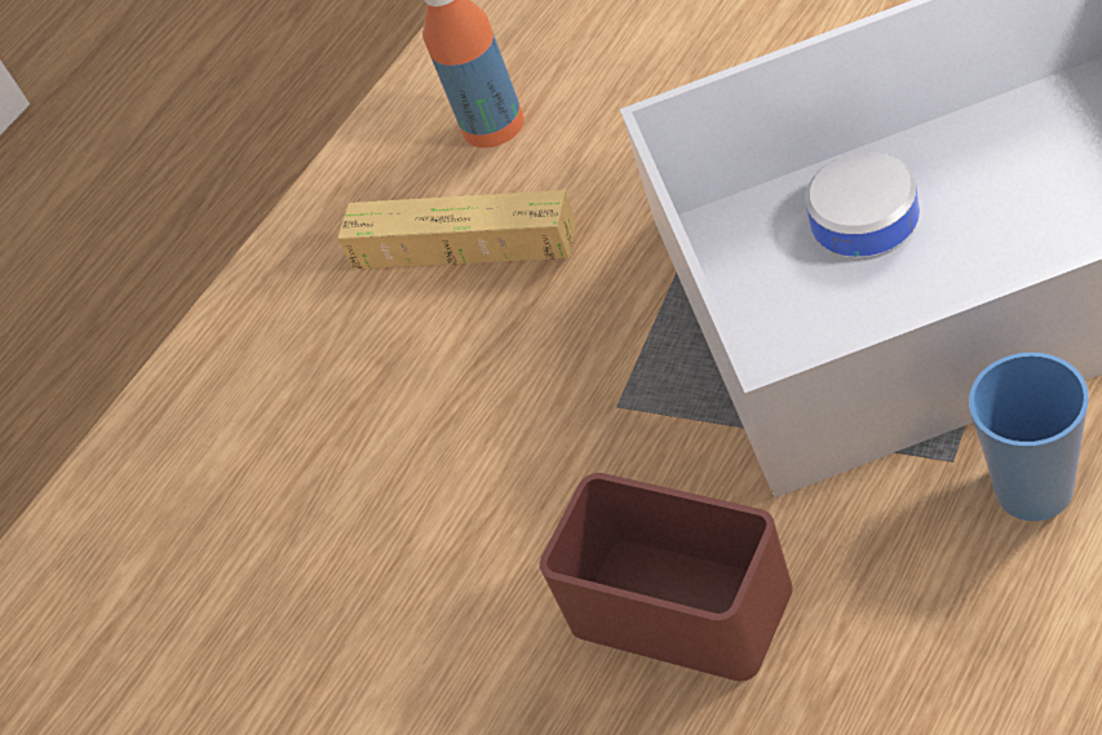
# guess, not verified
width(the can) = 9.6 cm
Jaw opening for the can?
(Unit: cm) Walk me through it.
Depth: about 130.8 cm
Edges: (808, 212), (917, 196)
Apparent size = sqrt((917 - 808)^2 + (212 - 196)^2) = 110 px
Focal length: about 1730 px
Physical size = depth * apparent size / focal length = 130.8 * 110 / 1730 = 8.3 cm
